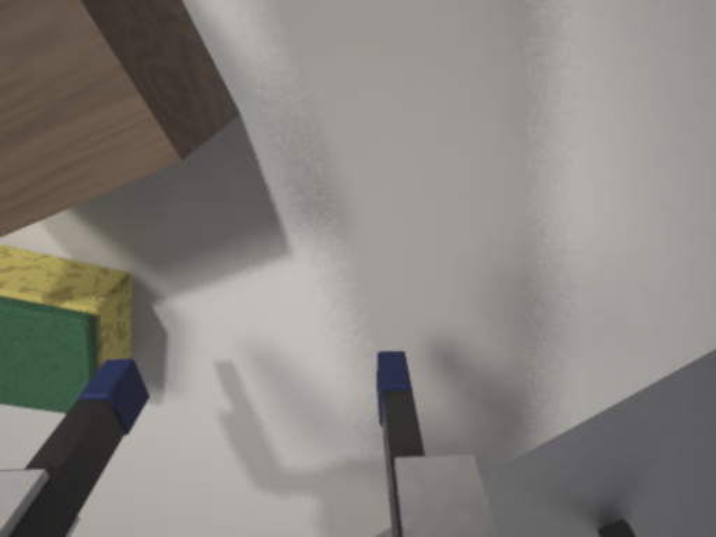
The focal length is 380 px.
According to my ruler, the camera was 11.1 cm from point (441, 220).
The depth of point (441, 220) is 11.1 cm.
